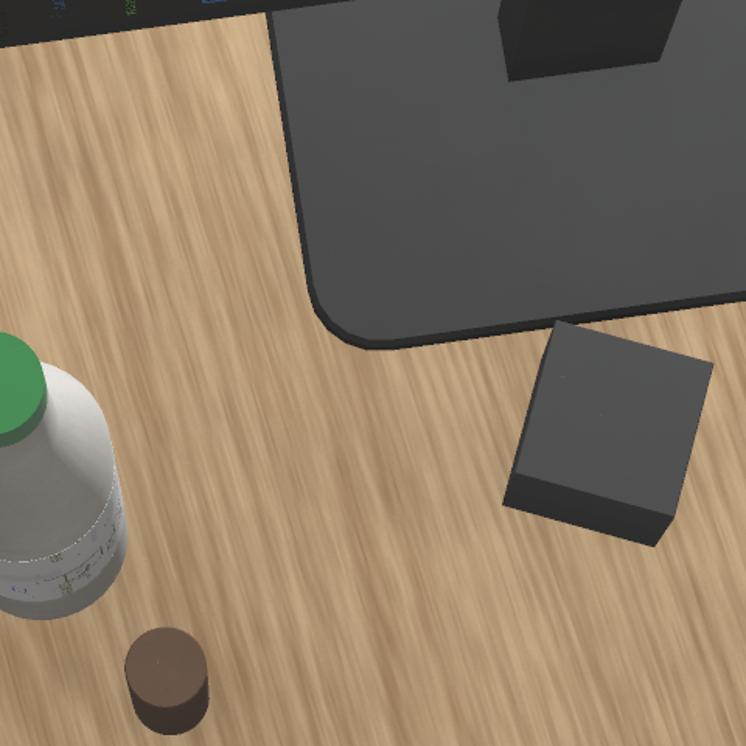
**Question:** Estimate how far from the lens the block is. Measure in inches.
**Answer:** Approximately 42.1 inches.

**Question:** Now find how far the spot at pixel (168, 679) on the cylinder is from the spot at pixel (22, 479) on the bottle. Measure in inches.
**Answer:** My estimate is 4.7 inches.

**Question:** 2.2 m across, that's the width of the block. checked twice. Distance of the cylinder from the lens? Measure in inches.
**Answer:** That's 40.8 inches.

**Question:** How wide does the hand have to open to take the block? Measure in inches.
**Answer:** It looks closer to 2.2 inches, so I'd double-check that 2.2 m.

